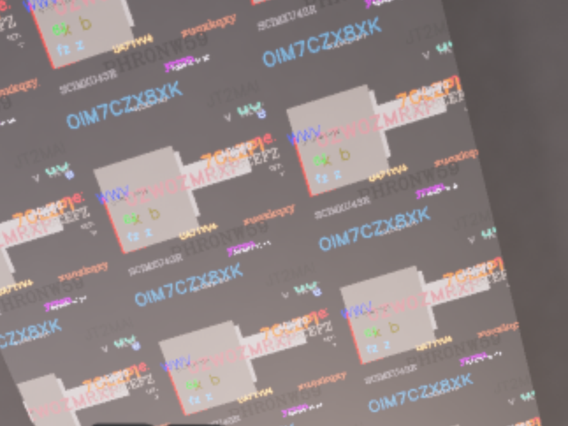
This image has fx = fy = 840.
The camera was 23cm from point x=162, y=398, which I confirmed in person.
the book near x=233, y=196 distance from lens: 21.2cm
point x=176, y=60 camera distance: 19.9cm
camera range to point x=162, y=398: 23cm
